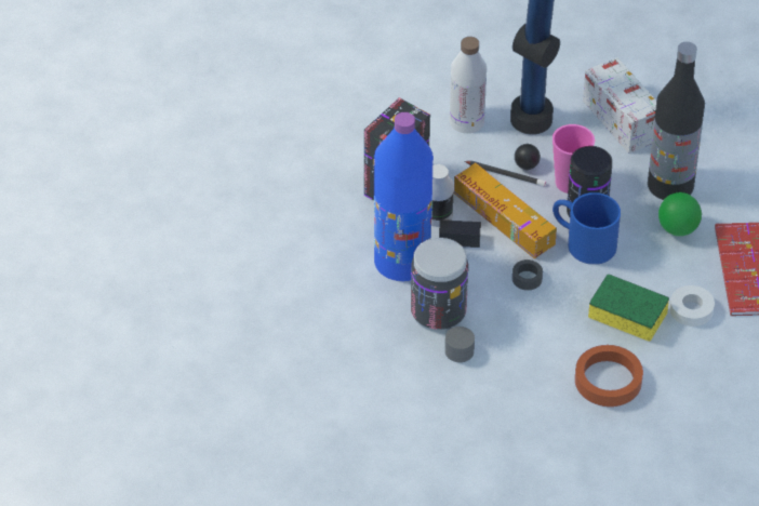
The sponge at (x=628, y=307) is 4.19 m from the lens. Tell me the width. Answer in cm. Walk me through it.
Depth ~ 419.0 cm (your figure)
Edge pixels: (620, 329), (637, 284)
Size in the image = sqrt((637 - 620)**2 + (329 - 284)**2) = 48 px
Focal length ~ 2740 px
True size = depth * size in the image / focal length = 419.0 * 48 / 2740 = 7.3 cm
